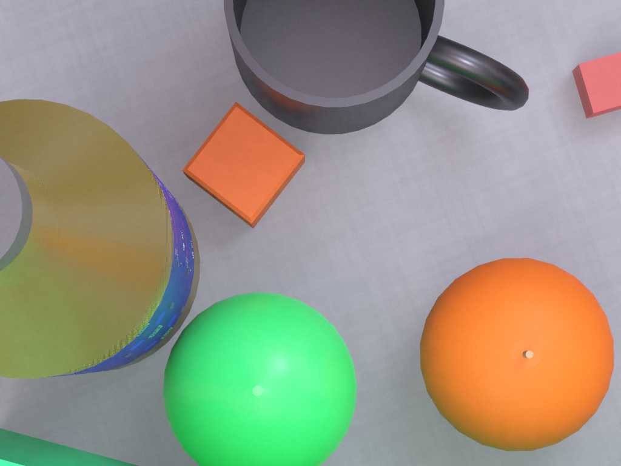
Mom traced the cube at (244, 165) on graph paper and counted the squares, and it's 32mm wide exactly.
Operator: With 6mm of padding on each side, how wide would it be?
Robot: 44mm
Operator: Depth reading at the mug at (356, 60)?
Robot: approximately 747mm
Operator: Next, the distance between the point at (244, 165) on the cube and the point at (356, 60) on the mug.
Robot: approximately 63mm
